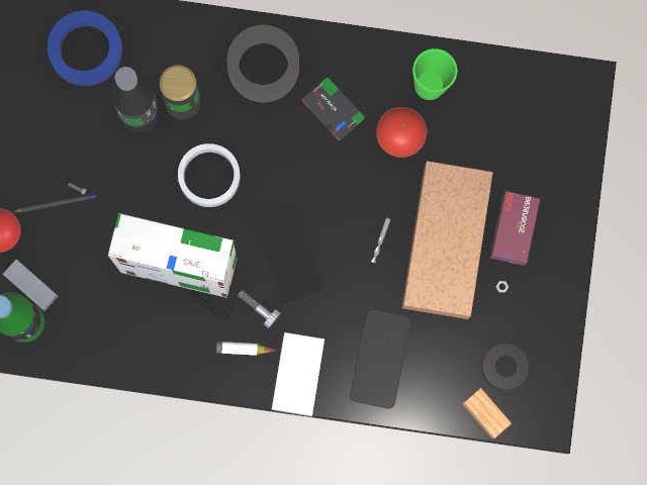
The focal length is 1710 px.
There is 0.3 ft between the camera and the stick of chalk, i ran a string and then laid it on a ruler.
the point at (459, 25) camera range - 10.8 ft
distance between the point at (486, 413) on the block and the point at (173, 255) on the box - 1.7 ft
